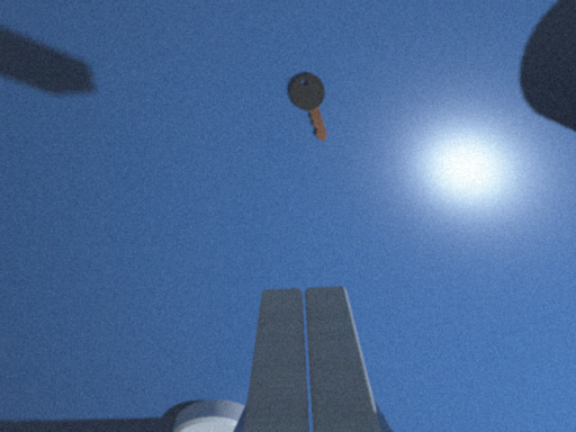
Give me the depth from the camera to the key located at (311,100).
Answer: 18.9 centimeters.
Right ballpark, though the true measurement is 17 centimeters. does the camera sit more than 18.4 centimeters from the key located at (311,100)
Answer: No.
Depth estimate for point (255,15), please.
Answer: 15.5 centimeters.
